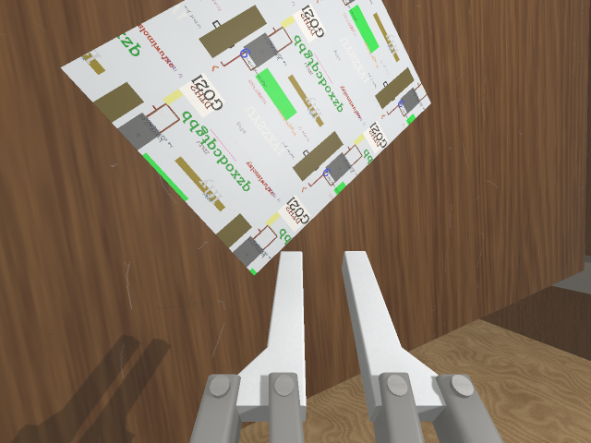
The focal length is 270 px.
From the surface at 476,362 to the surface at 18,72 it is 0.82 metres.
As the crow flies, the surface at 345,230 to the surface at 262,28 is 0.208 metres.
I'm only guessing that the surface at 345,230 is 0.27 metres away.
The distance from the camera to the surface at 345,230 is 0.293 metres.
